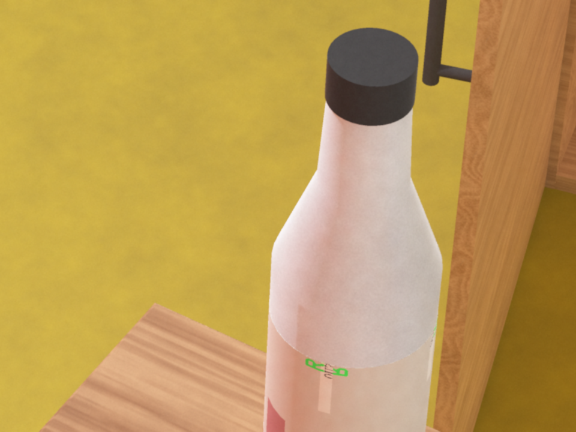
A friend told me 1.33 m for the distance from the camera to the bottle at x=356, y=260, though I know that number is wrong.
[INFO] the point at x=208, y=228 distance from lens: 2.25 m
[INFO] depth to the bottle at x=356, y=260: 0.94 m
